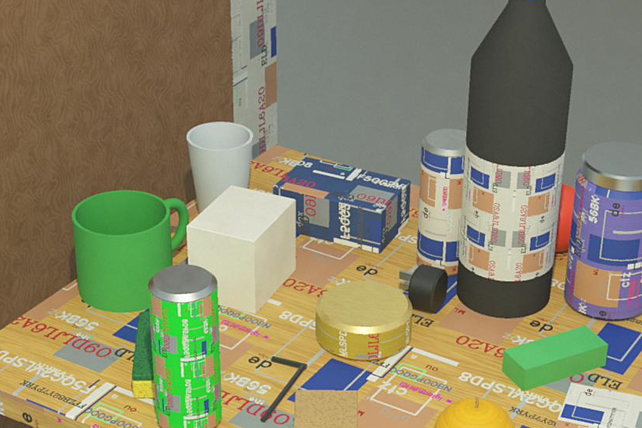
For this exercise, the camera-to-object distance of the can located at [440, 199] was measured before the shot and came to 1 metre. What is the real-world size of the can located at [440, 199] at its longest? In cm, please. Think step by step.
Distance ≈ 100.0 cm (your figure)
Opposite edges: (435, 266), (444, 129)
Apparent size = √((444 − 435)² + (266 − 129)²) = 137 px
Focal length ≈ 1490 px
Physical size = distance × apparent size ÷ focal length = 100.0 × 137 ÷ 1490 = 9.2 cm
